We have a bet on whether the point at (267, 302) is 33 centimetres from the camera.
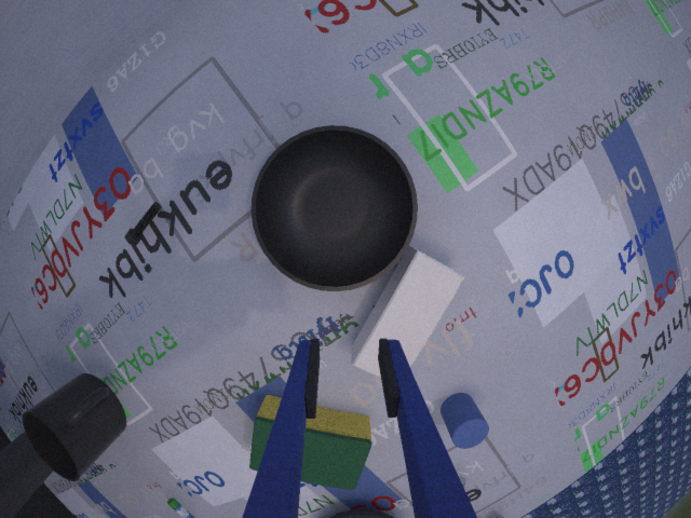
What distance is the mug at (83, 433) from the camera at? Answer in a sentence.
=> Measured from the camera, the mug at (83, 433) is 19.1 centimetres away.
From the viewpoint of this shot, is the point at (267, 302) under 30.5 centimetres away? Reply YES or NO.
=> YES
